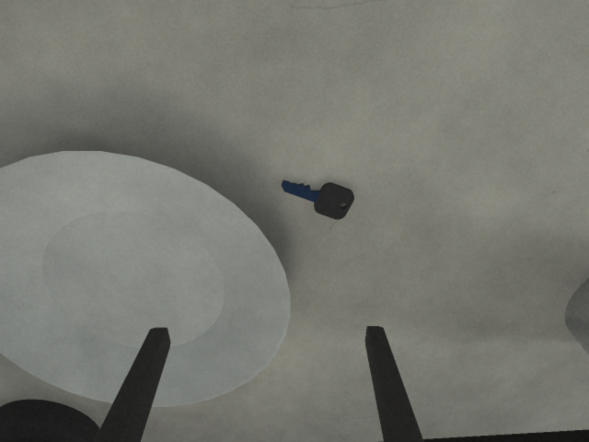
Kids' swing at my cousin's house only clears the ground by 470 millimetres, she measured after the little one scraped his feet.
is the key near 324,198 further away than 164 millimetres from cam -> Yes
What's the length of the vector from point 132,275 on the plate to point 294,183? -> 119 millimetres
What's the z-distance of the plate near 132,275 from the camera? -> 249 millimetres
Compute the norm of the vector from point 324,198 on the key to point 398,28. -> 92 millimetres
